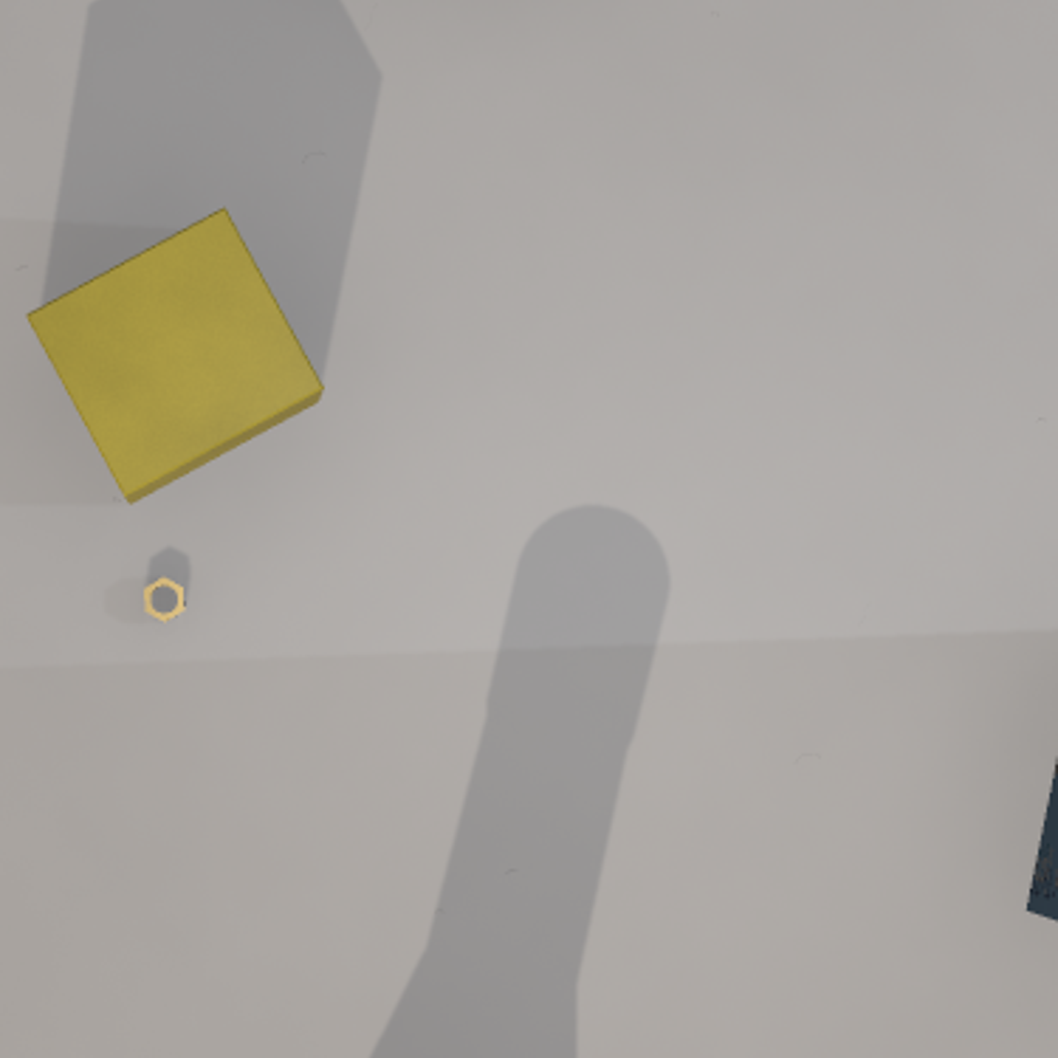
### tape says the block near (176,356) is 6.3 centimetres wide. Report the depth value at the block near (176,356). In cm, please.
Relative to the camera, the block near (176,356) sits at a depth of 99.2 centimetres.

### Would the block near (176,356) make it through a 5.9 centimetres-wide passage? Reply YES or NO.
NO

